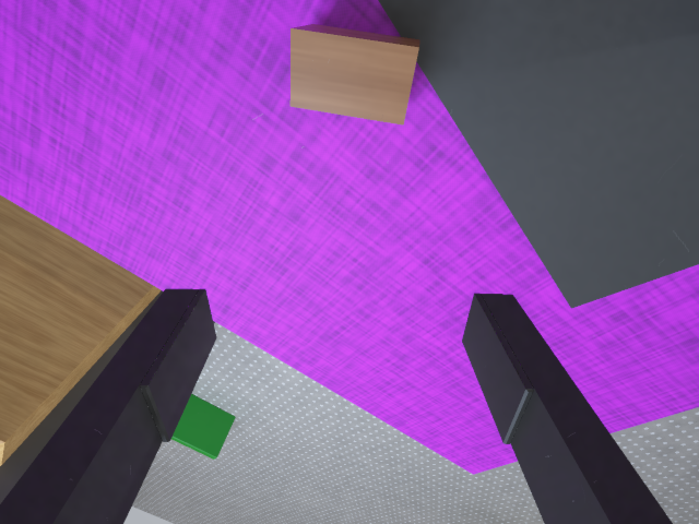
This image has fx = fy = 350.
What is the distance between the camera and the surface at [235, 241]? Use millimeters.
307 mm

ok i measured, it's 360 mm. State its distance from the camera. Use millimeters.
360 mm

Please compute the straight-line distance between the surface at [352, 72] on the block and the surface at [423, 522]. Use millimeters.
3320 mm

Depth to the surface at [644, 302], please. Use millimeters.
320 mm

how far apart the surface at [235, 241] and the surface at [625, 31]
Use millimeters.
342 mm

